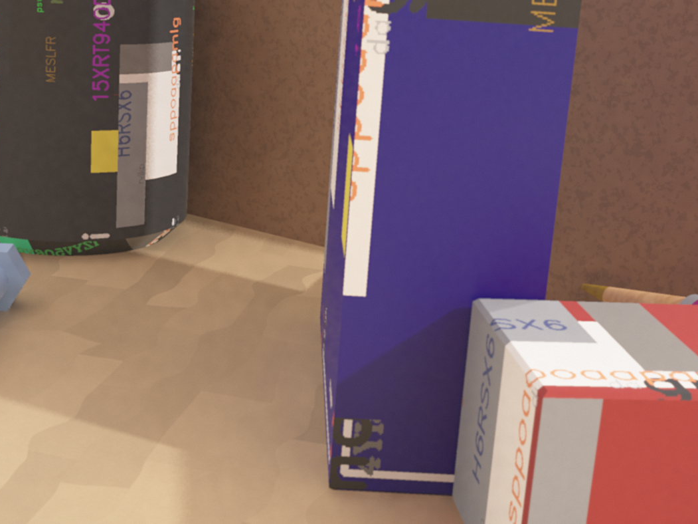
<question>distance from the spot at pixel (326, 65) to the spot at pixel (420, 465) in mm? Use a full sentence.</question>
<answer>Between the spot at pixel (326, 65) and the spot at pixel (420, 465), the distance is 181 mm.</answer>
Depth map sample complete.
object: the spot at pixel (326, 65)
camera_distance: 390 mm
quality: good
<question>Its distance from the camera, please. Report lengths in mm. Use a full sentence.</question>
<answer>The spot at pixel (326, 65) sits 390 mm from the camera.</answer>
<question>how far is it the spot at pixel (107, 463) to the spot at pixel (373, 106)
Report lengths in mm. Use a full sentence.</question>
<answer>The spot at pixel (107, 463) and the spot at pixel (373, 106) are 87 mm apart.</answer>
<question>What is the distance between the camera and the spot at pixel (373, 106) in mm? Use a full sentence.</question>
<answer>The z-distance from the camera to the spot at pixel (373, 106) is 218 mm.</answer>
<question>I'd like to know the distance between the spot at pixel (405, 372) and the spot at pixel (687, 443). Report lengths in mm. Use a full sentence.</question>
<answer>The segment joining the spot at pixel (405, 372) and the spot at pixel (687, 443) has a length of 58 mm.</answer>
